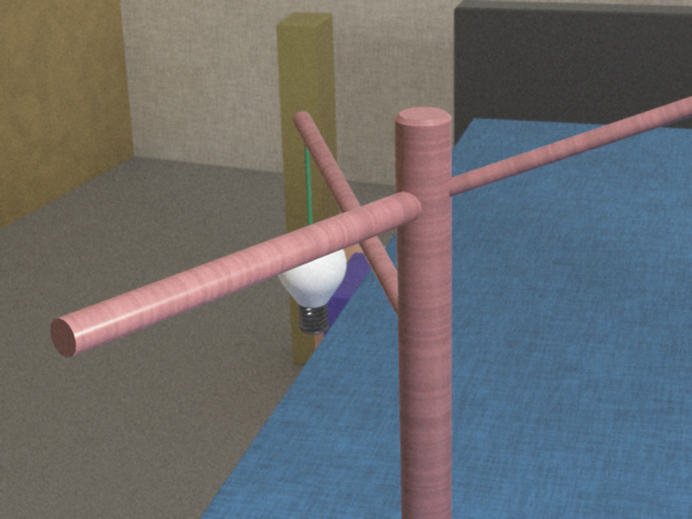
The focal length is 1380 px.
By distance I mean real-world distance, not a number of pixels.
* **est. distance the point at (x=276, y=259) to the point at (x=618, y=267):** 92.2 cm
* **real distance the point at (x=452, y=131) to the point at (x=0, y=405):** 160.8 cm
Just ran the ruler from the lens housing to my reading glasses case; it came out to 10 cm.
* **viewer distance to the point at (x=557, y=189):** 160.3 cm
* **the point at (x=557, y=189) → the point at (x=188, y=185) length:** 257.8 cm
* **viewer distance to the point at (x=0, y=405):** 282.1 cm
